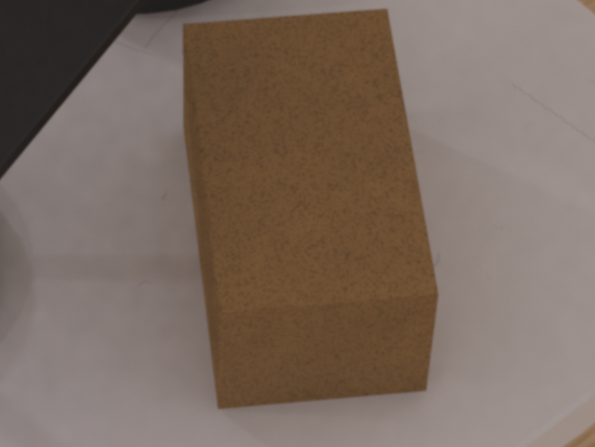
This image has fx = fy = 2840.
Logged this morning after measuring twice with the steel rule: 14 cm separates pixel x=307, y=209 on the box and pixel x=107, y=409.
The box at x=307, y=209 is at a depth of 133 cm.
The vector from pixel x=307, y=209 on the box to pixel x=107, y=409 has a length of 14 cm.
